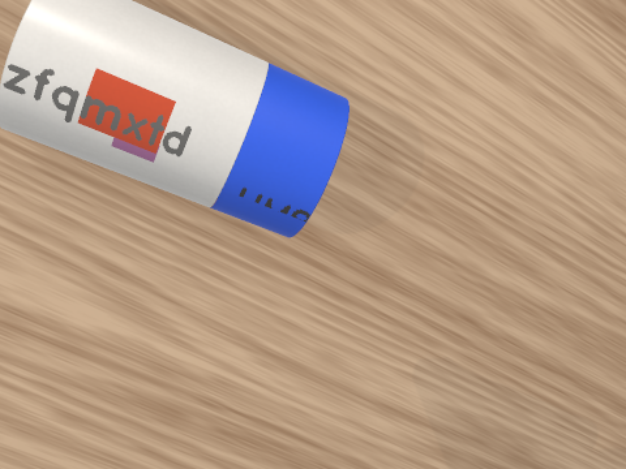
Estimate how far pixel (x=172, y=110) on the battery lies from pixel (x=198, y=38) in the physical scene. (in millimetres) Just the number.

17

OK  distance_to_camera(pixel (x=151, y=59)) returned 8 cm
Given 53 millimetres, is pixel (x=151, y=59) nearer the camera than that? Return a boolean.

False

